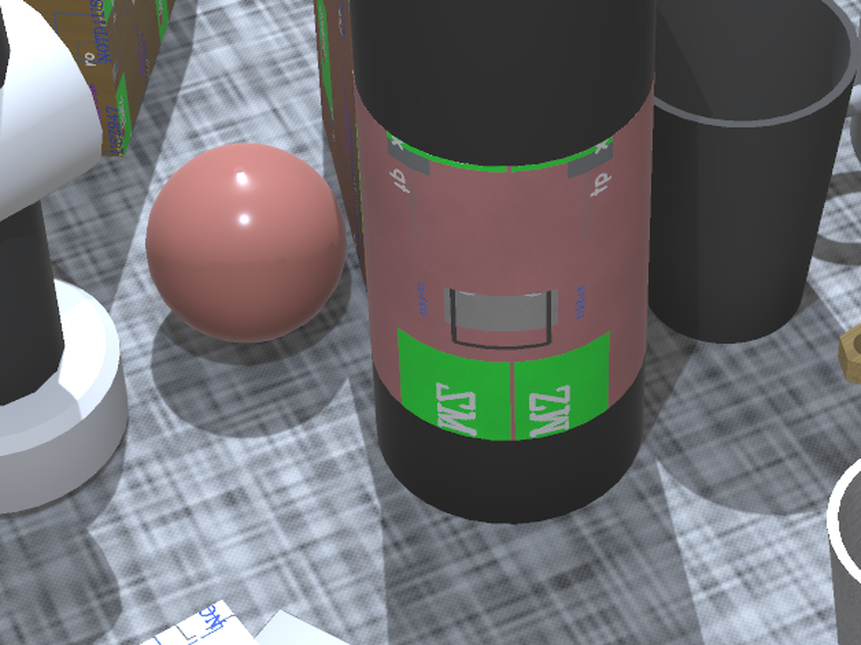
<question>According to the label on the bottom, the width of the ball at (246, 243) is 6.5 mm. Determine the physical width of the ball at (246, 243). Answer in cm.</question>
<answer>That 6.5 mm doesn't fit this picture. I'd estimate 6.5 centimeters.</answer>
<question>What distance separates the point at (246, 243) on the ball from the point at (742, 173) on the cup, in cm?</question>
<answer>16.2 centimeters</answer>
